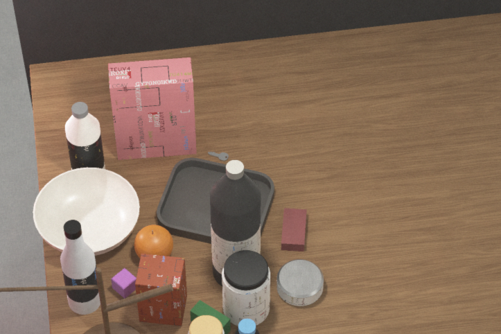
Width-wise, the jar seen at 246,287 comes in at 8 cm.
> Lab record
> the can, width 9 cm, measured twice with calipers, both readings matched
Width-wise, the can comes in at 9 cm.
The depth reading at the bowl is 299 cm.
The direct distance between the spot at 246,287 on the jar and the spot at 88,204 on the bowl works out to 46 cm.
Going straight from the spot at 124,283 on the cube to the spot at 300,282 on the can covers 34 cm.
